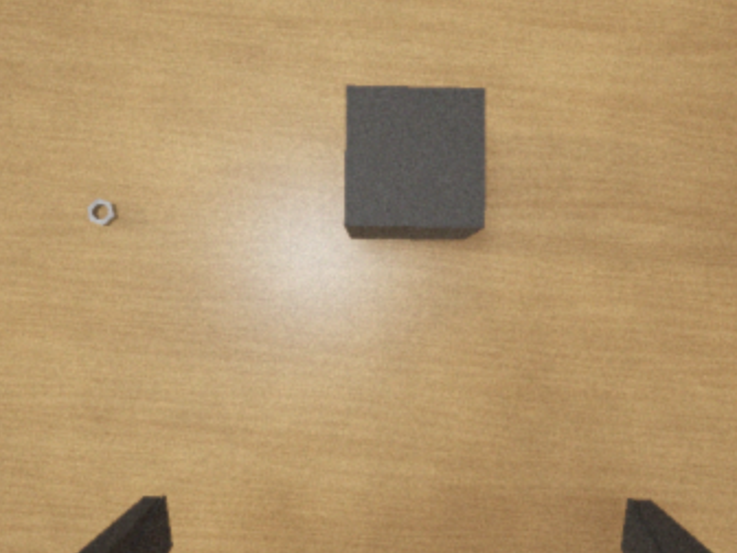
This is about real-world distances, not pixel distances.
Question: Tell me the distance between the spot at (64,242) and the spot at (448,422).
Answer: Around 17.7 centimetres

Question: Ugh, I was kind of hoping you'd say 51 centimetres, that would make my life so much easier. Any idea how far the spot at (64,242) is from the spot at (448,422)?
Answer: Around 17.7 centimetres

